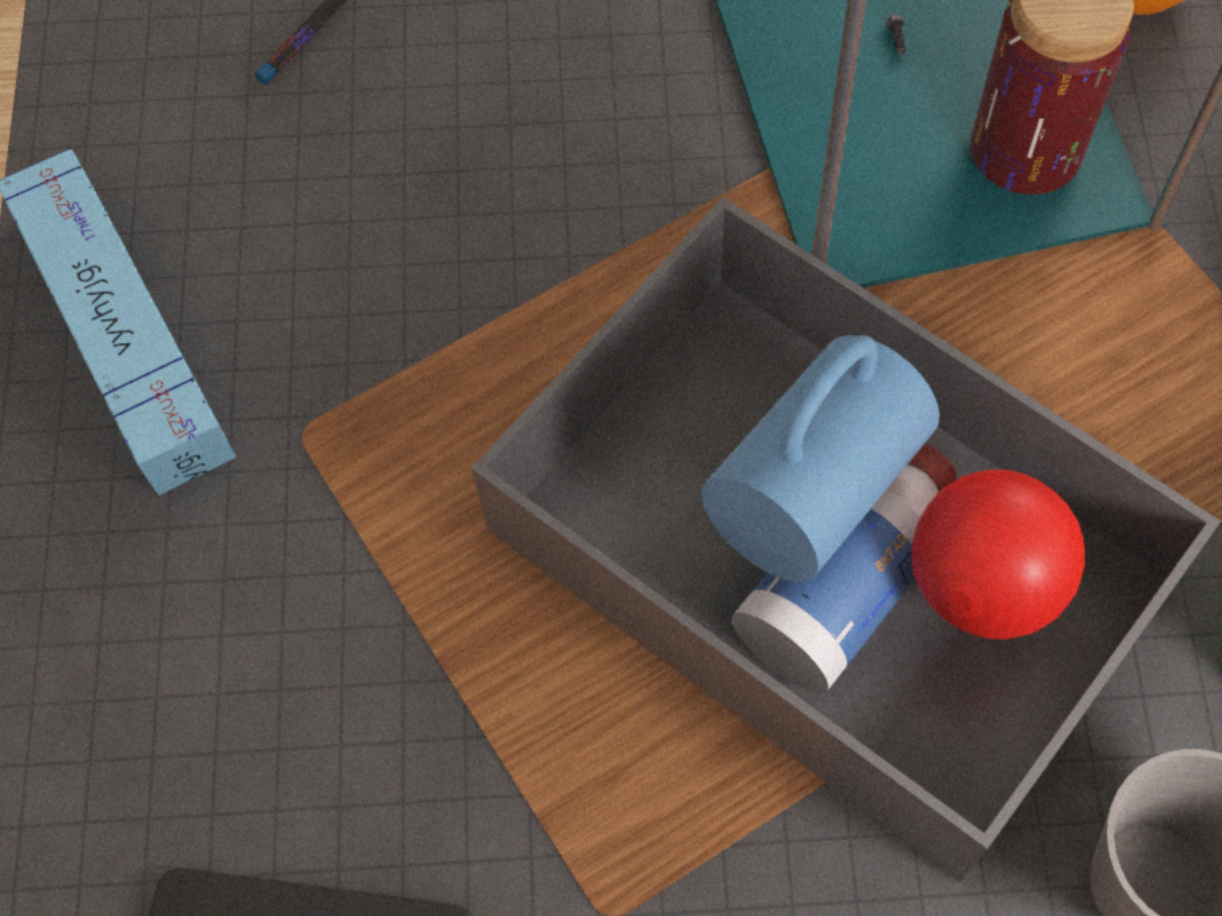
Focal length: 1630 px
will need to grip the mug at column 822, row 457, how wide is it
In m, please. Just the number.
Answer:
0.064
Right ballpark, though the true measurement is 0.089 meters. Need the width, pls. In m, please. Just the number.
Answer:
0.089
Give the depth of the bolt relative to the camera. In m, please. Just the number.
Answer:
1.345
